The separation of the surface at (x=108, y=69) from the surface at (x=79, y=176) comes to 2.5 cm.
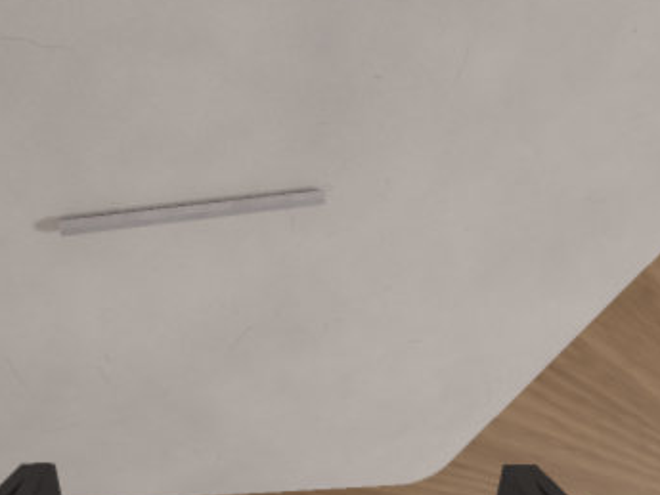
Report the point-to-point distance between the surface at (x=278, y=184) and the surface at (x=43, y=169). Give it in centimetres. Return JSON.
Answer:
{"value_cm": 5.4}
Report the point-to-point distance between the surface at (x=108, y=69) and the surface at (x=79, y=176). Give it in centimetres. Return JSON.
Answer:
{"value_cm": 2.5}
